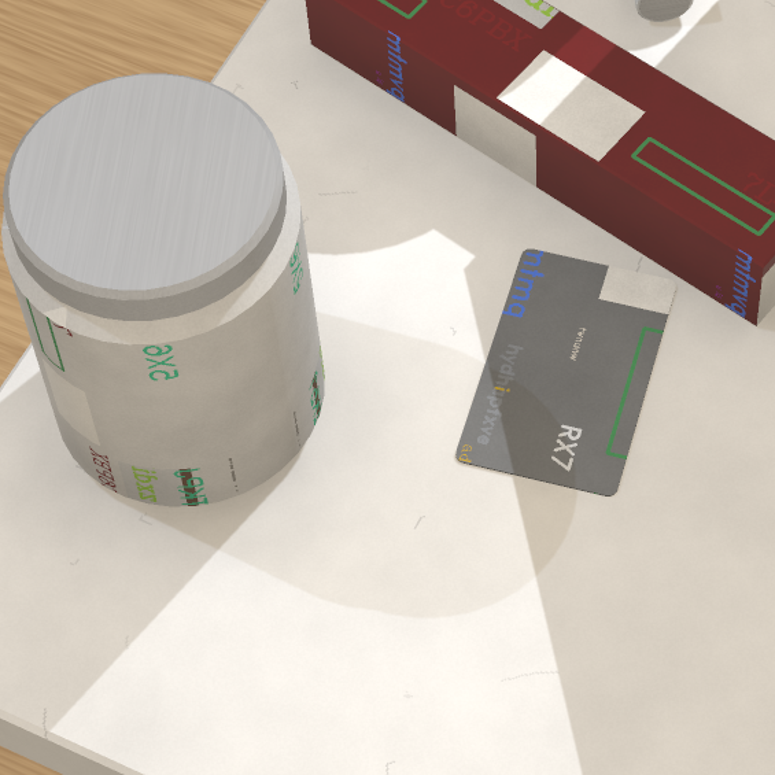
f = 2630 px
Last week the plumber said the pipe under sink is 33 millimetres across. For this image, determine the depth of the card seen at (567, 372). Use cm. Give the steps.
True span ≈ 5.4 cm
Edge pixels: (490, 349), (645, 394)
Span in pixels = √((645 - 490)² + (394 - 349)²) = 161 px
Distance = focal length × true span / span in pixels = 2630 × 5.4 / 161 = 88.2 cm
